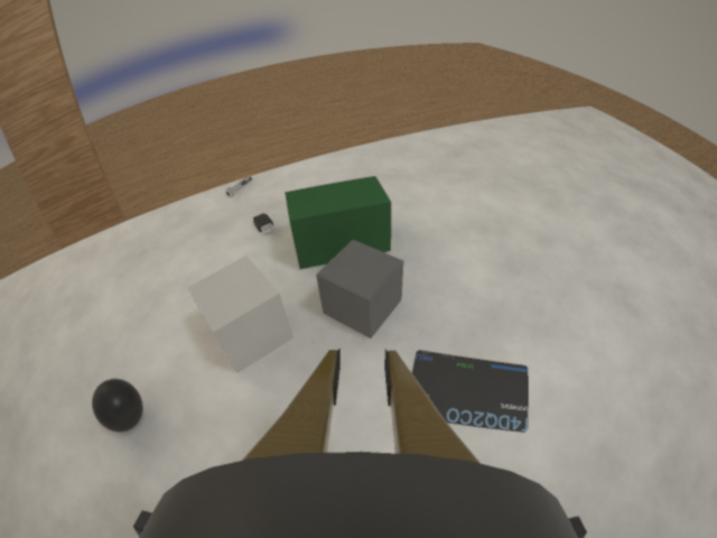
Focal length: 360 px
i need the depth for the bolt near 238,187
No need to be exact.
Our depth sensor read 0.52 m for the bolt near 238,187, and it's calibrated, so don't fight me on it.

0.52 m

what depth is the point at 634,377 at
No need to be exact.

0.27 m

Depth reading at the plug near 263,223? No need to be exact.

0.45 m

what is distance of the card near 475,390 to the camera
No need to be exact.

0.28 m

